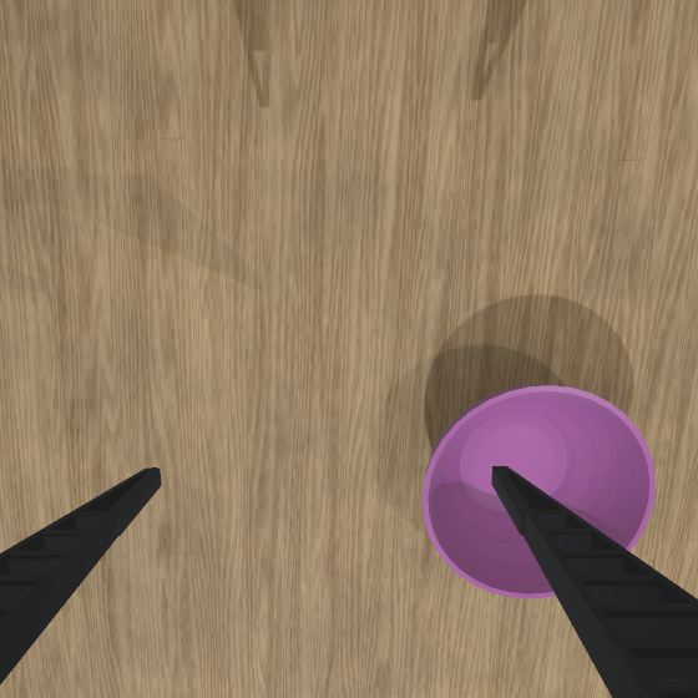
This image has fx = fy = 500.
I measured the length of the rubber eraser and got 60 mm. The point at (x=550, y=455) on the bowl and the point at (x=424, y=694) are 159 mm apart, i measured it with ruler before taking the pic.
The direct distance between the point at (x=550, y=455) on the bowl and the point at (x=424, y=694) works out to 159 mm.
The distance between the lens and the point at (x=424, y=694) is 287 mm.
